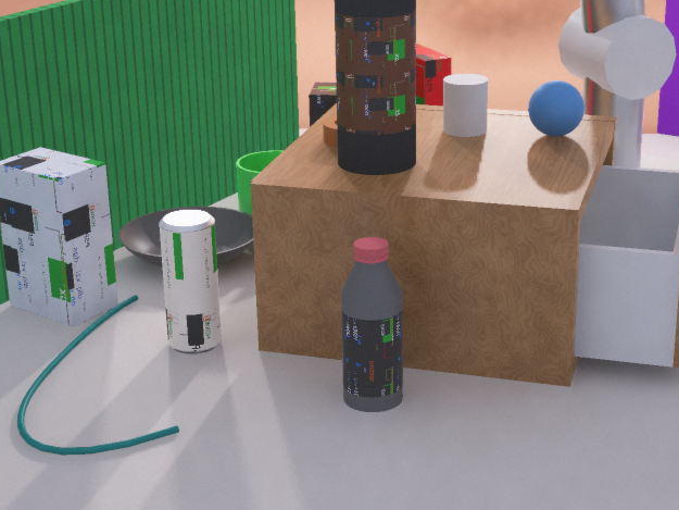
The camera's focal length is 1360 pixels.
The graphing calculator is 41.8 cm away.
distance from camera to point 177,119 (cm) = 196
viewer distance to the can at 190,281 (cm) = 130.2
